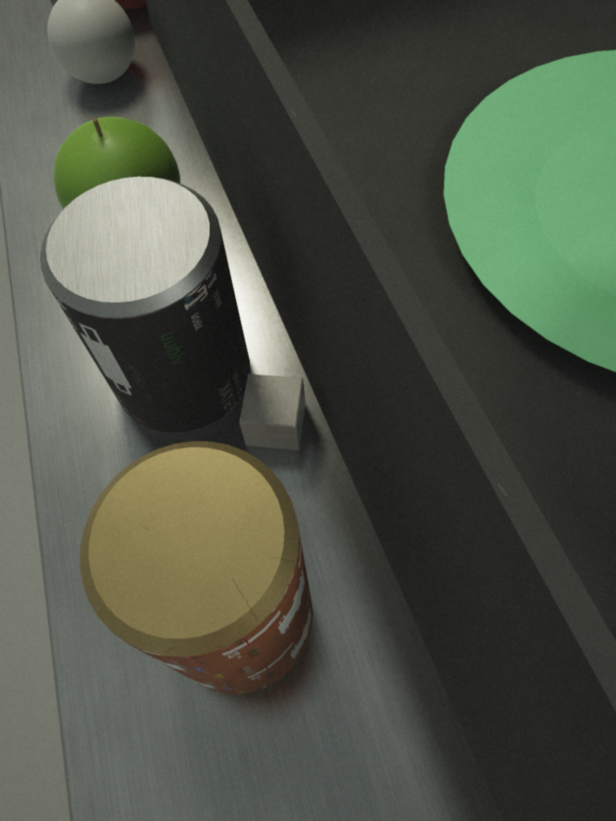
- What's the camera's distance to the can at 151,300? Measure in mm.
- The camera is 256 millimeters from the can at 151,300.
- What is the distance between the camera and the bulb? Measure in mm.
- Roughly 441 millimeters from the viewpoint.
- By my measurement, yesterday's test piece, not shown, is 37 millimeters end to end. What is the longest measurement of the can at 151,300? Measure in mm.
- Around 124 millimeters, longest side.
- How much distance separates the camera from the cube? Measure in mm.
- Close to 323 millimeters.
